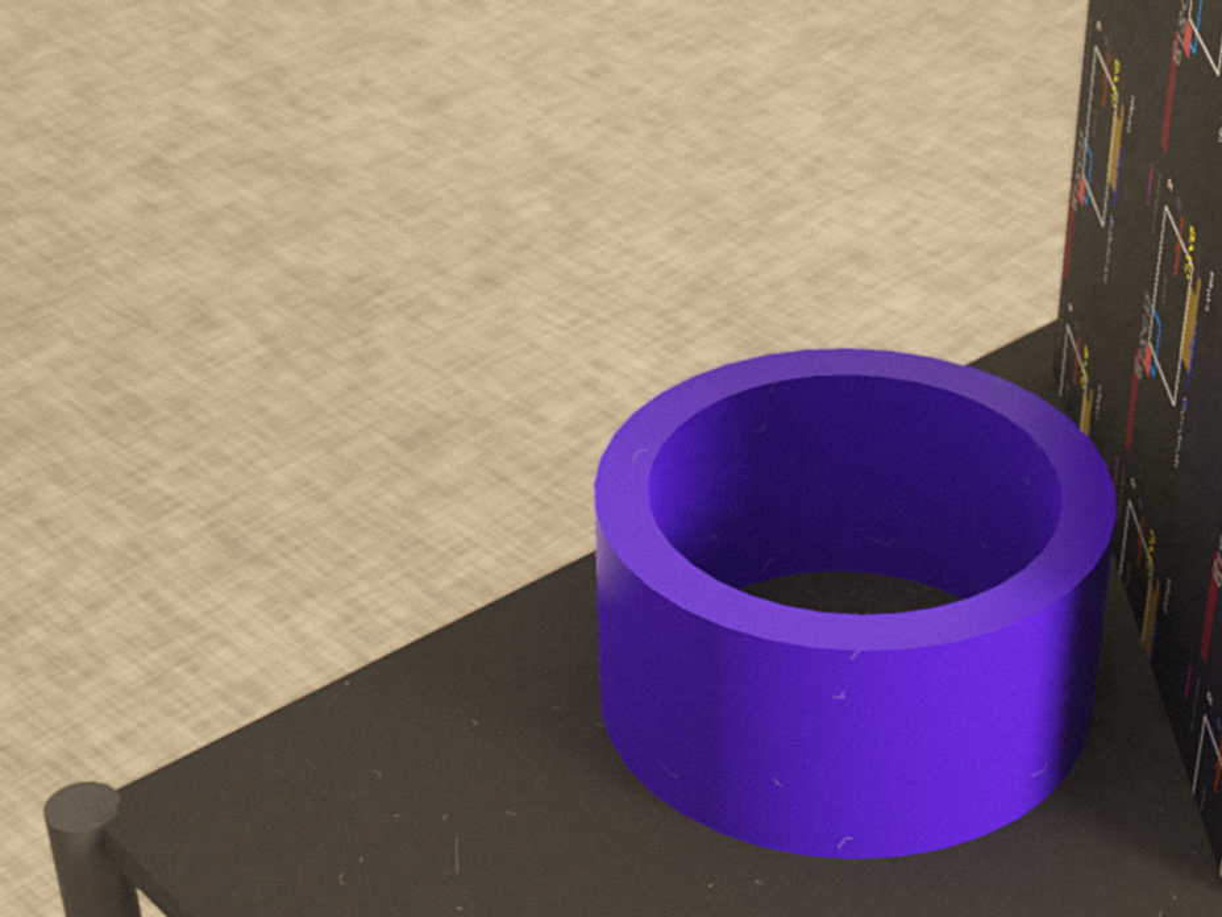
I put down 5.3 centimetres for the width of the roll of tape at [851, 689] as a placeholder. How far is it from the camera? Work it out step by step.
Real size ≈ 9.1 cm
Edge pixels: (598, 603), (1104, 603)
Size in pixels = 1104 - 598 = 506 px
Focal length ≈ 2570 px
Depth = focal length * real size / size in pixels = 2570 * 9.1 / 506 = 46.2 cm
